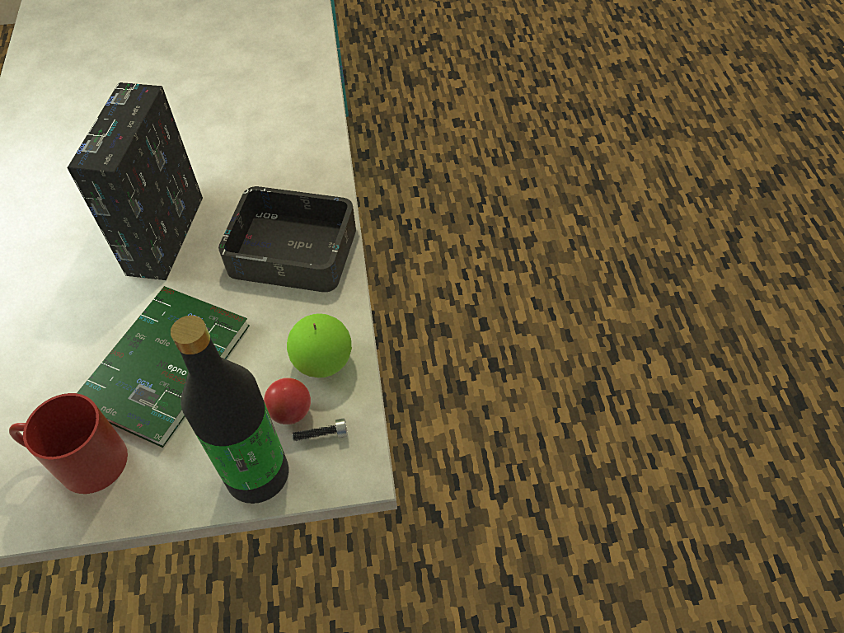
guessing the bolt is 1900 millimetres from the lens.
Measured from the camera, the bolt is 922 millimetres away.
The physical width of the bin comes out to 173 millimetres.
